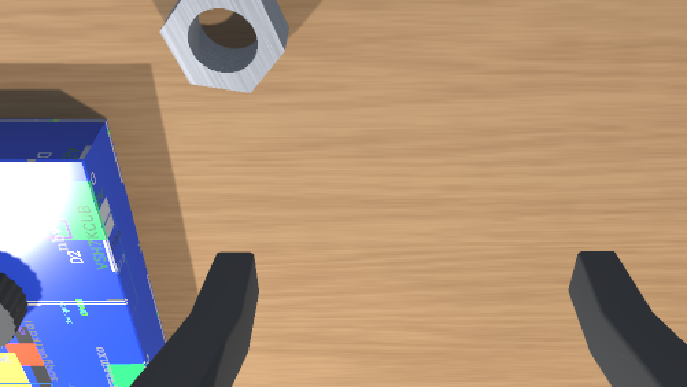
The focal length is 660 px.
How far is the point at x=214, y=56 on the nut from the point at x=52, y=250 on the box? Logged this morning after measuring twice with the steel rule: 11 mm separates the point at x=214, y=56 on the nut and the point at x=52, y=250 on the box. Roughly 11.3 cm. The 11 mm figure must have the wrong number or unit.
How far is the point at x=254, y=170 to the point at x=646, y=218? 18.7 cm
